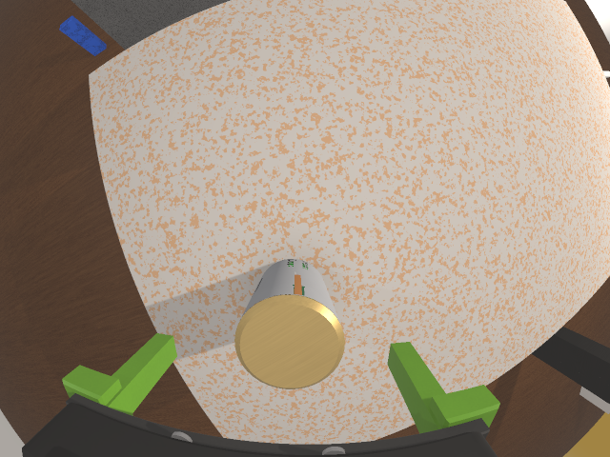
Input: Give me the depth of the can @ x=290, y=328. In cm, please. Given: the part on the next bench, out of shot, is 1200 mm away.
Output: Approx. 14.4 centimetres
